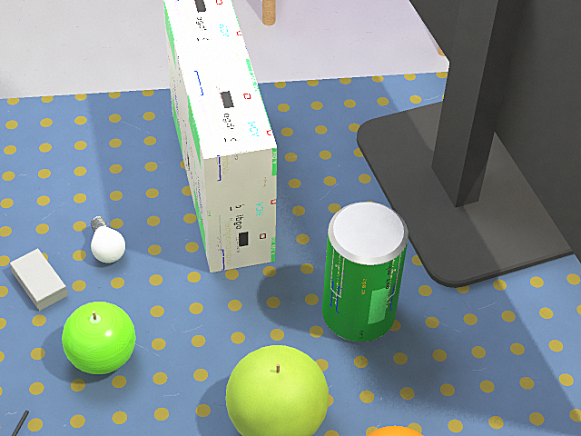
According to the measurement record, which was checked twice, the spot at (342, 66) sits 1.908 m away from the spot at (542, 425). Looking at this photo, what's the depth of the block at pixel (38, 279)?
Depth: 1.317 m.

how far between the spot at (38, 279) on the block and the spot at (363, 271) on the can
0.39 m

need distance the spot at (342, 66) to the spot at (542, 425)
I'll go with the given 1.908 m.

